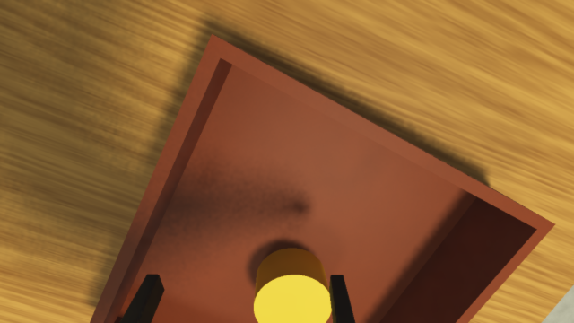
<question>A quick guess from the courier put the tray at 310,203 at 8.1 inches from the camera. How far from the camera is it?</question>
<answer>It's about 6.6 inches away.</answer>
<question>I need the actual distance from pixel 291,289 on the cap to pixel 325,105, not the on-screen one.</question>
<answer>Around 3.9 inches, point to point.</answer>
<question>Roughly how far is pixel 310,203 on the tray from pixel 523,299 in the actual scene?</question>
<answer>About 6.4 inches, straight-line.</answer>
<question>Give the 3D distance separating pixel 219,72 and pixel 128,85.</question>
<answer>The distance is about 2.3 inches.</answer>
